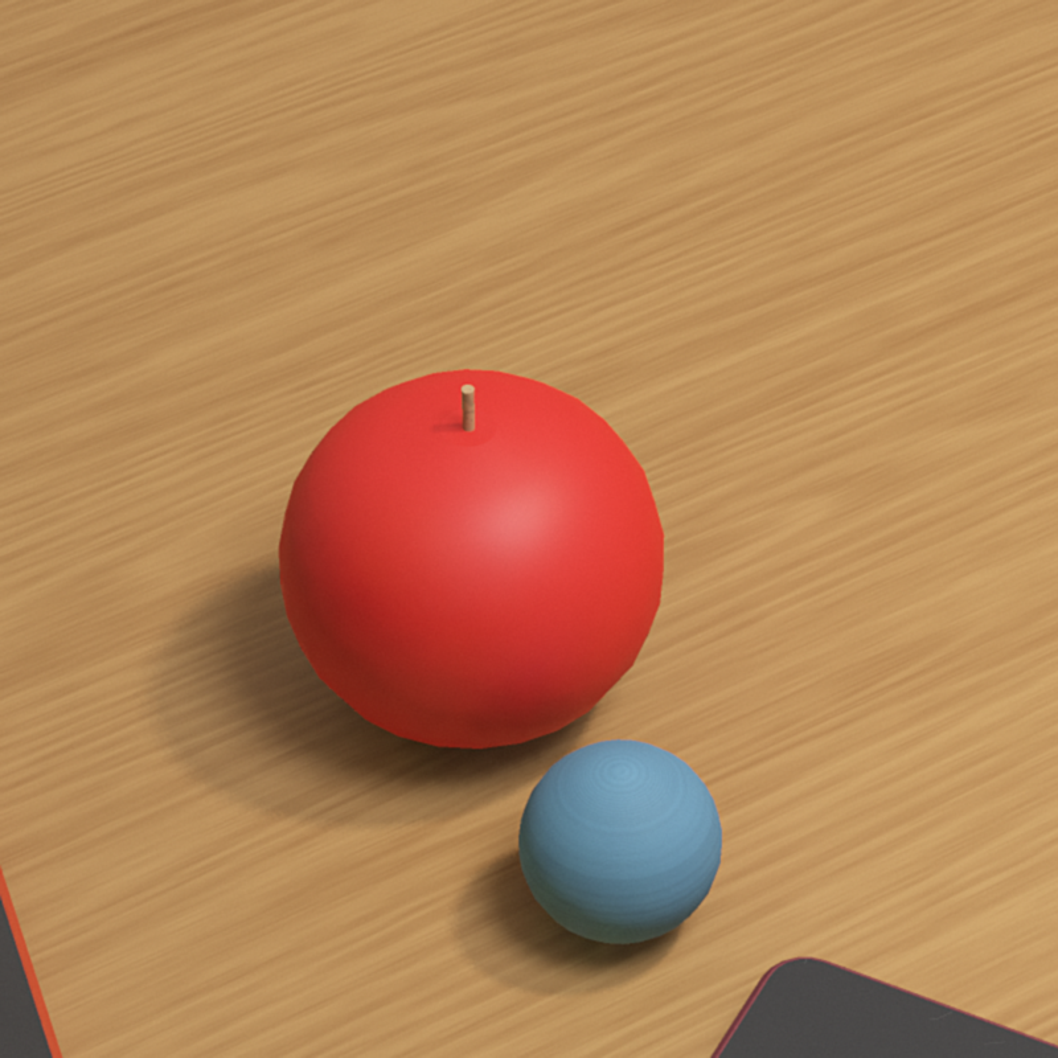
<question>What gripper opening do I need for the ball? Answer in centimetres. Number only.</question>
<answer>3.9</answer>
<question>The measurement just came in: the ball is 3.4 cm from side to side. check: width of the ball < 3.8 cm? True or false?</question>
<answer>true</answer>
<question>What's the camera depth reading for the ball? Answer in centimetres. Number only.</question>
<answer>84.7</answer>
